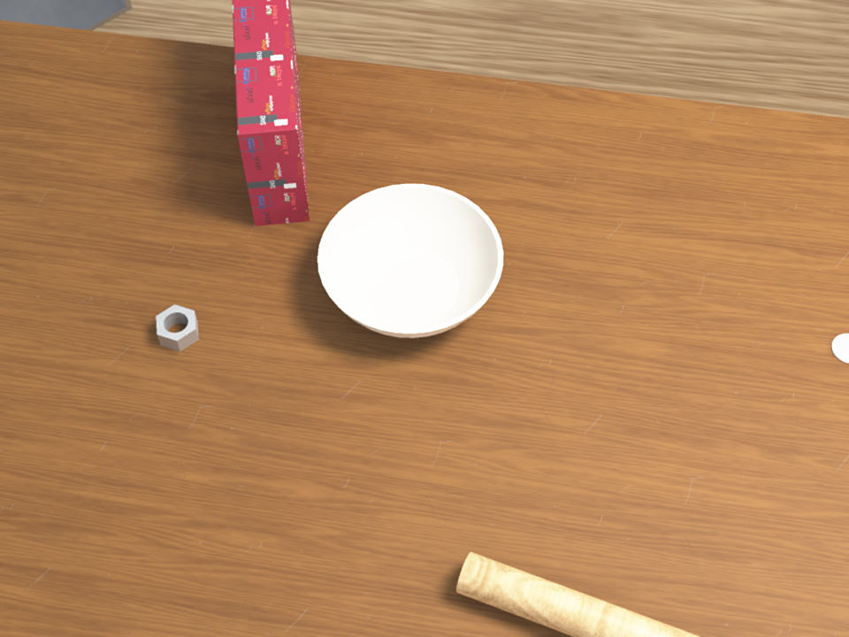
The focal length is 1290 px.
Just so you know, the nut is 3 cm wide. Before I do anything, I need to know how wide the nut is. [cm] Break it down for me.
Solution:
Real size = 3.0 cm (from the question)
There's nothing to calculate: the width is 3.0 cm.
